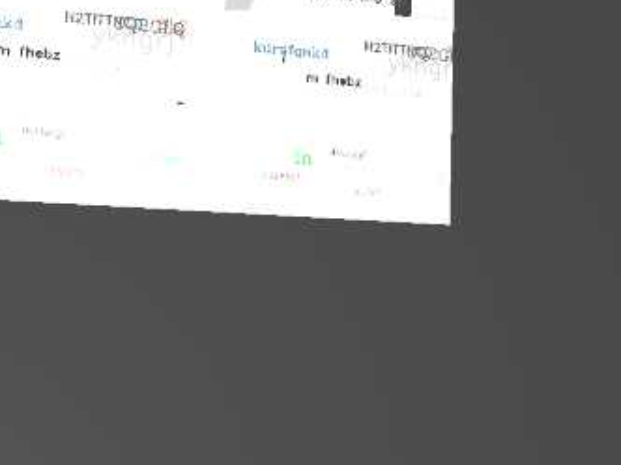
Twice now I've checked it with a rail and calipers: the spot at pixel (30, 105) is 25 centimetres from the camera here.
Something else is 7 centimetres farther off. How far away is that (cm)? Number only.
32
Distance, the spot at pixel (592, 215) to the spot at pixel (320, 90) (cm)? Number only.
11
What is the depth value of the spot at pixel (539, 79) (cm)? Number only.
31
